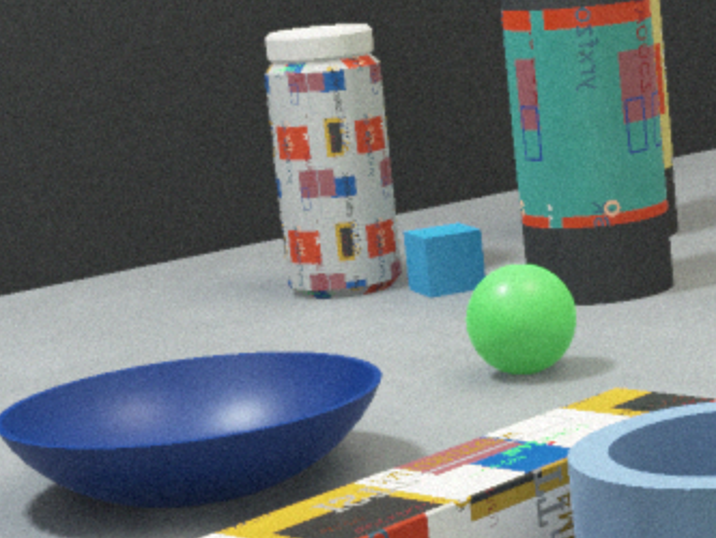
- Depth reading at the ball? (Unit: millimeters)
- roughly 985 mm
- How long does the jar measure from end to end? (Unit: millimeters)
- roughly 145 mm
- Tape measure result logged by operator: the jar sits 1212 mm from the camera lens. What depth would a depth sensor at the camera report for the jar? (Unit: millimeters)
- 1212 mm
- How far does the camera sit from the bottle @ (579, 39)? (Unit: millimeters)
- roughly 1130 mm
